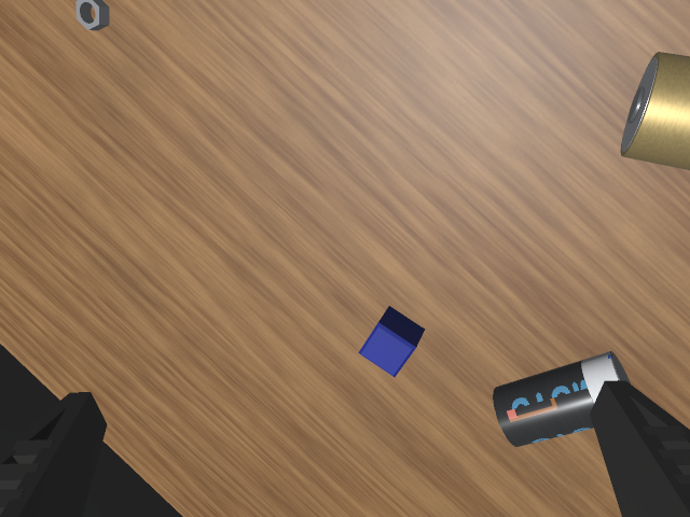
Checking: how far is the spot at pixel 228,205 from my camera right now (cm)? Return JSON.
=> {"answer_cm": 26.4}
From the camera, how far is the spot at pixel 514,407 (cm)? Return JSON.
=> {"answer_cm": 22.2}
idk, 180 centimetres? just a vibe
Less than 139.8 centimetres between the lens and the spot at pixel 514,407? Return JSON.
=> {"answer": true}
